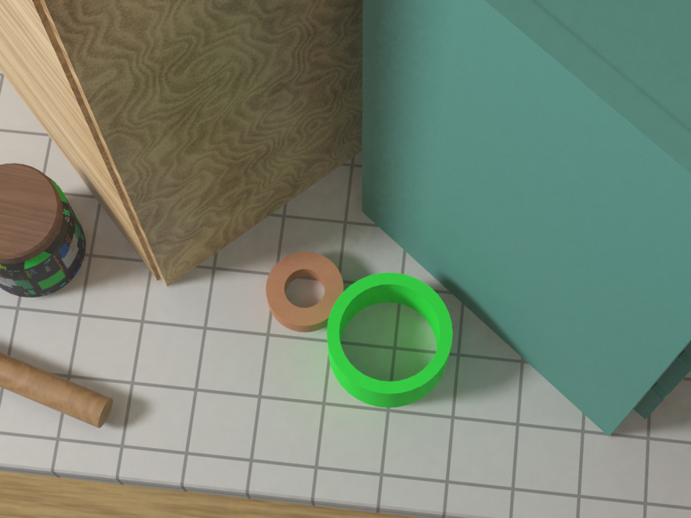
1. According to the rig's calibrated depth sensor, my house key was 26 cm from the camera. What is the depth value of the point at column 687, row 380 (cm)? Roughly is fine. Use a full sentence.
The point at column 687, row 380 is at a depth of 110 cm.
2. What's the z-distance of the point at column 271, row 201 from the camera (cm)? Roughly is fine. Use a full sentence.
Seen from the camera, the point at column 271, row 201 lies at a depth of 112 cm.
